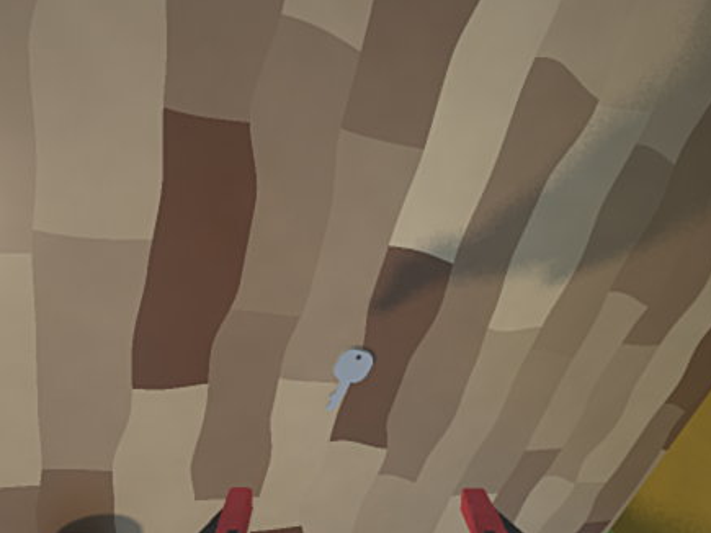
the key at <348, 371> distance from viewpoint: 27cm.
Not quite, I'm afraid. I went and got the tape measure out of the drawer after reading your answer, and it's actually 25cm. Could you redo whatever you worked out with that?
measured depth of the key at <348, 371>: 25cm.
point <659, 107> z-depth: 25.1cm.
